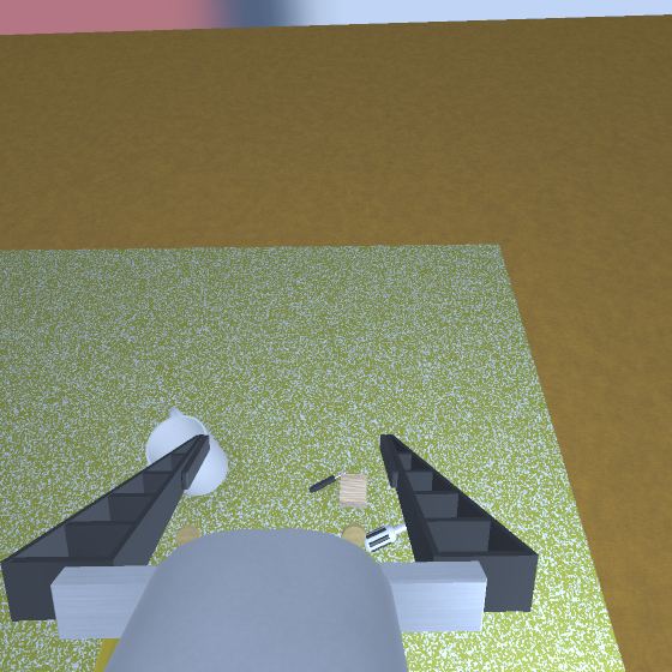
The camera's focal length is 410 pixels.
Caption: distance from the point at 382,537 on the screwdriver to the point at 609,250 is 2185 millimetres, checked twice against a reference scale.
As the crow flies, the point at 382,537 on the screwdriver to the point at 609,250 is 2185 millimetres.
